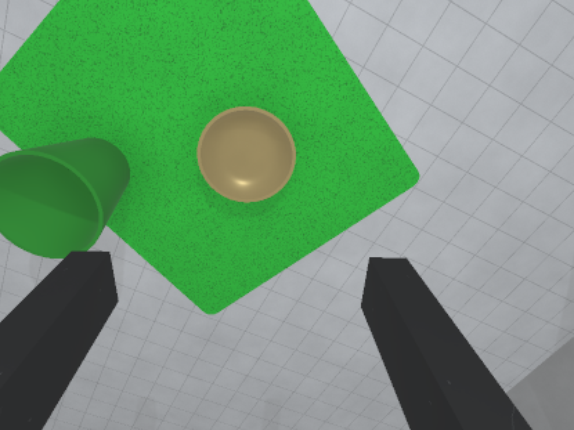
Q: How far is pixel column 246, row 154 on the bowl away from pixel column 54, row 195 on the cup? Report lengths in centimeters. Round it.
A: Around 18 cm.
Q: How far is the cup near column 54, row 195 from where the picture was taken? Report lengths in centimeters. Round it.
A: Around 29 cm.
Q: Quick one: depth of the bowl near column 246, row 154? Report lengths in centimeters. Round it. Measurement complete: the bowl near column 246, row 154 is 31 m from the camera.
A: That 31 m doesn't fit this picture. I'd estimate 31 cm.
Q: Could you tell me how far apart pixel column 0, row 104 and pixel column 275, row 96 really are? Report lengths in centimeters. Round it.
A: Around 24 cm.
